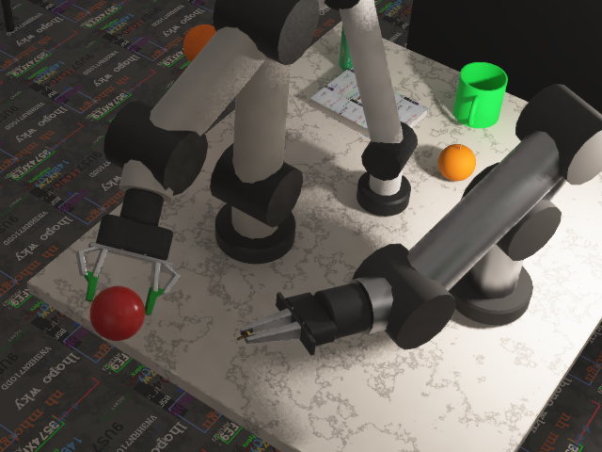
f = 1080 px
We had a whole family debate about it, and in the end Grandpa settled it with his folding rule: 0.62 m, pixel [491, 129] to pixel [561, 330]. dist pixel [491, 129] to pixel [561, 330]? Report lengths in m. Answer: 0.62 m
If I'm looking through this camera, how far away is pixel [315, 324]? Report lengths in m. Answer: Roughly 1.81 m
